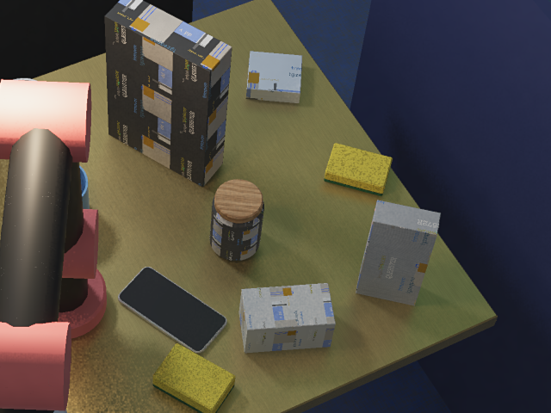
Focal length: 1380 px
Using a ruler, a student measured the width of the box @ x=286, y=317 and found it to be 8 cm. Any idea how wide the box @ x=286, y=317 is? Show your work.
True size ≈ 8.0 cm (your figure)
Answer: 8.0 cm
